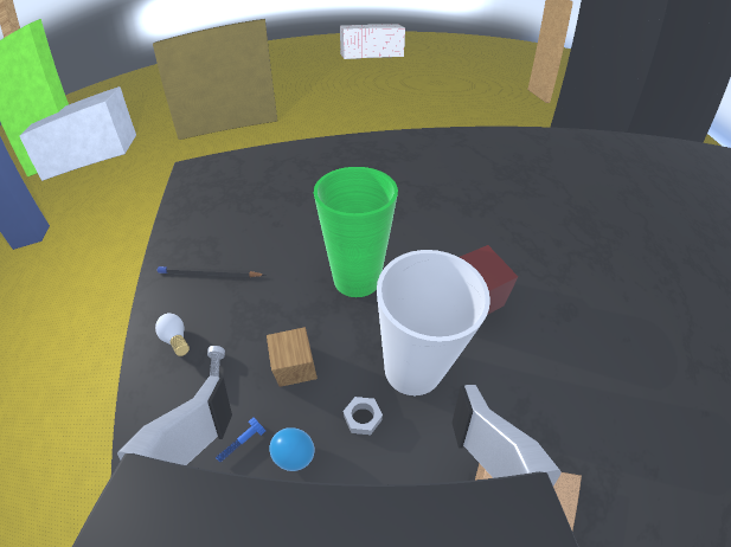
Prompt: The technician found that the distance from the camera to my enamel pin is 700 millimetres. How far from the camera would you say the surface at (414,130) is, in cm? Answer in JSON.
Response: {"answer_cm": 57.2}

